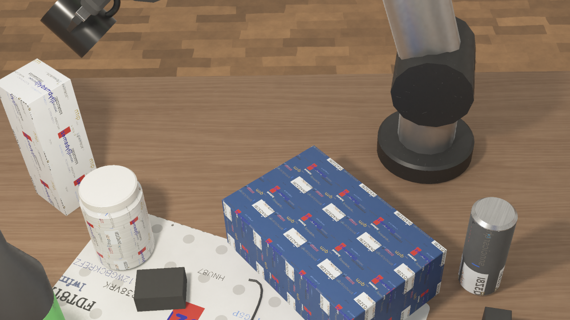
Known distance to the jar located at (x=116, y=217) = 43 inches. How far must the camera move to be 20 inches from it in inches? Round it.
23
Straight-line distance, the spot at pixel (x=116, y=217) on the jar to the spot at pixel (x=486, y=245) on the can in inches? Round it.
21
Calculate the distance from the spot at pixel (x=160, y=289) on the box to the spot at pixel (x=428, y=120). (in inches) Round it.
19
